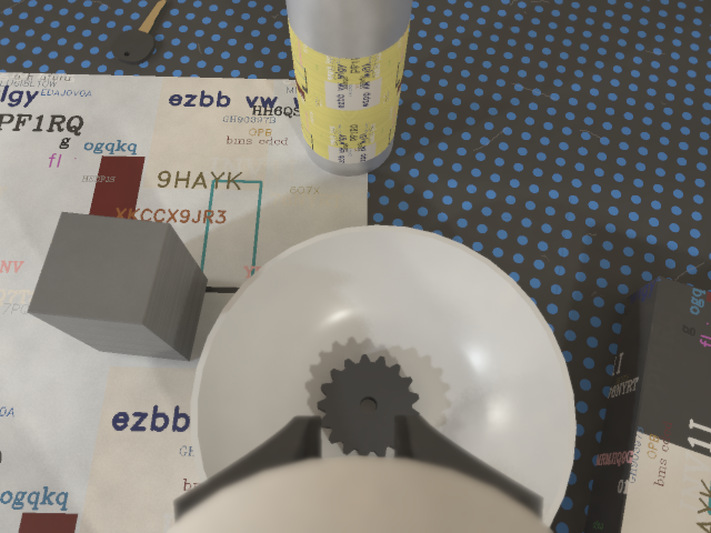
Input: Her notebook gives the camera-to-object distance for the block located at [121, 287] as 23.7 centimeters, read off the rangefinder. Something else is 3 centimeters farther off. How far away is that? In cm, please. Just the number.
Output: 26.7
